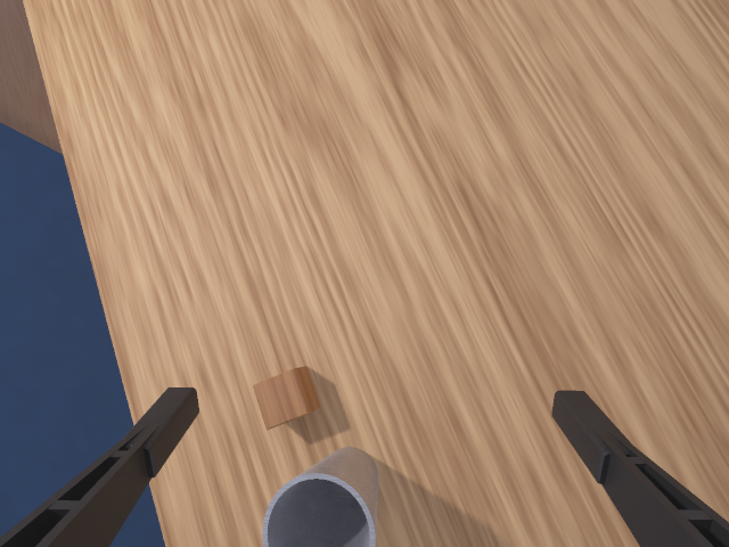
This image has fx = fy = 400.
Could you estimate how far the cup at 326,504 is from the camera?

Depth: 30.2 centimetres.

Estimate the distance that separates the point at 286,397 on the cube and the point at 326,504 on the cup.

Around 8.7 centimetres, point to point.

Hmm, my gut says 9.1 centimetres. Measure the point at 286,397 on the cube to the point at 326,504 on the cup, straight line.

Around 8.7 centimetres.

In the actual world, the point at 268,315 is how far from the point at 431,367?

Approximately 14.8 centimetres.

